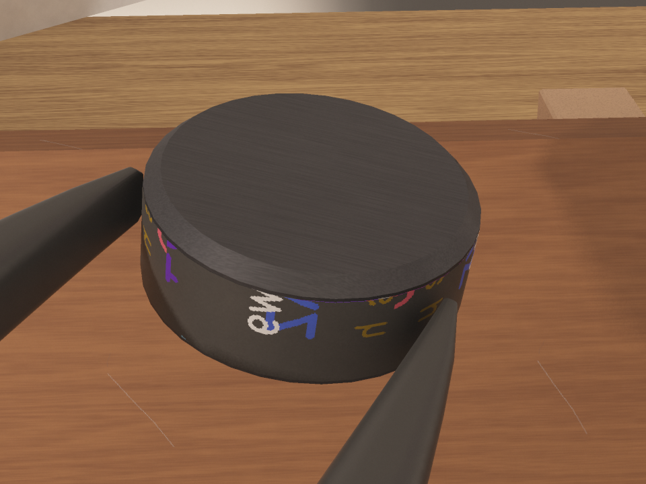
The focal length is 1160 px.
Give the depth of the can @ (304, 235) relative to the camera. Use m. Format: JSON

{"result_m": 0.27}

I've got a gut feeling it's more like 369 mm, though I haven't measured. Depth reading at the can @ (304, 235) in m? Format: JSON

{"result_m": 0.27}

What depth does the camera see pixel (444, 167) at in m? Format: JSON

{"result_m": 0.3}

